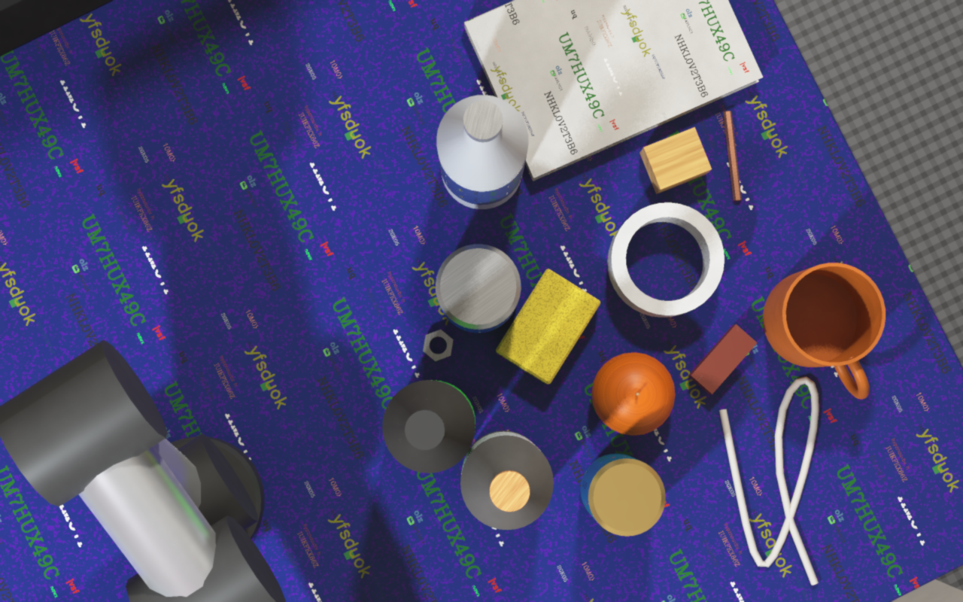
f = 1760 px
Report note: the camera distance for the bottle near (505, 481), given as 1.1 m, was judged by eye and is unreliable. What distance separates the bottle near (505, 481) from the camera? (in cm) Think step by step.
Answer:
Actual span ≈ 7.9 cm
Edges: (471, 447), (540, 516)
Span in pixels = √((540 − 471)² + (516 − 447)²) = 98 px
Distance = focal length × actual span / span in pixels = 1760 × 7.9 / 98 = 141.9 cm
